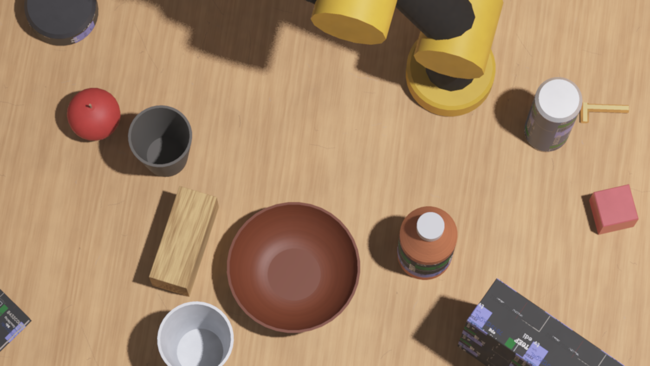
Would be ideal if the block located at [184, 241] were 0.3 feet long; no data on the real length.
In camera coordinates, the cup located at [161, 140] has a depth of 7.8 feet.
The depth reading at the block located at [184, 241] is 7.6 feet.
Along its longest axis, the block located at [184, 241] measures 0.4 feet.
